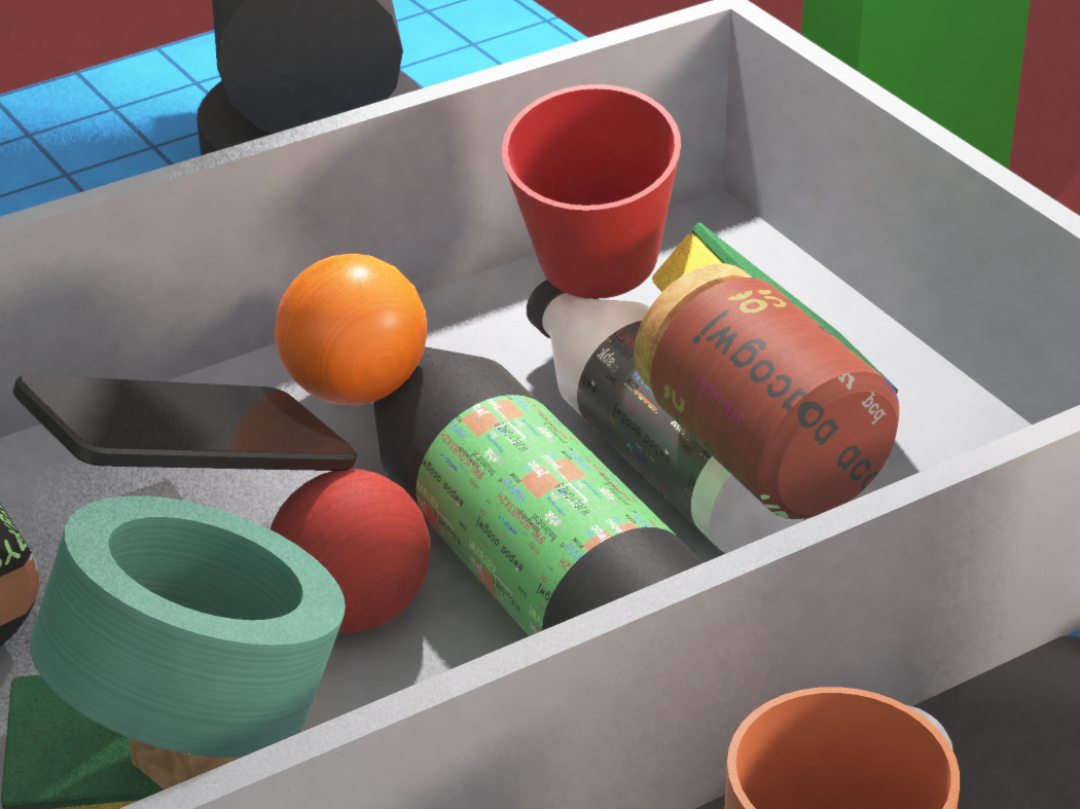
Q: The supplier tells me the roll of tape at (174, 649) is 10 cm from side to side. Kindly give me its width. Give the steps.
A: Actual span ≈ 10.0 cm (as stated)
There's nothing to calculate: the width is 10.0 cm.
